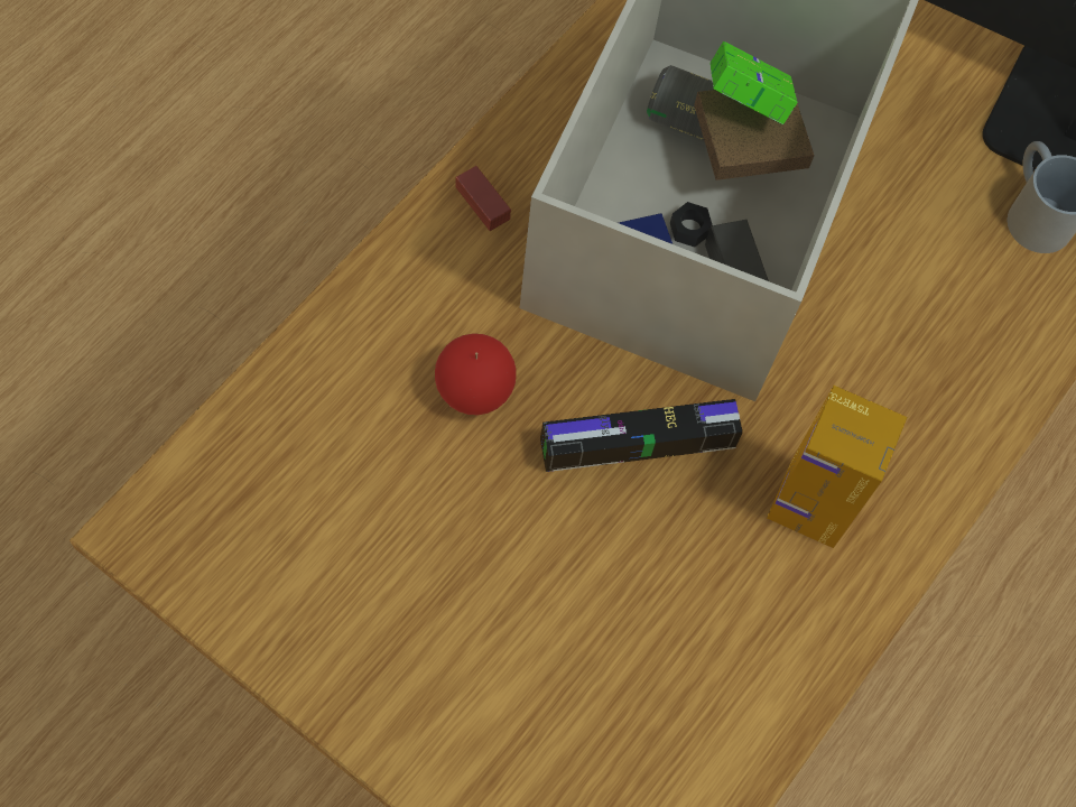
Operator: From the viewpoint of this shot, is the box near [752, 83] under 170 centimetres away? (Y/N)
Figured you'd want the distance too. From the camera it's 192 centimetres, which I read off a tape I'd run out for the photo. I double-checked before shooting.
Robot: N
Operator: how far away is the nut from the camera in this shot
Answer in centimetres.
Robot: 205
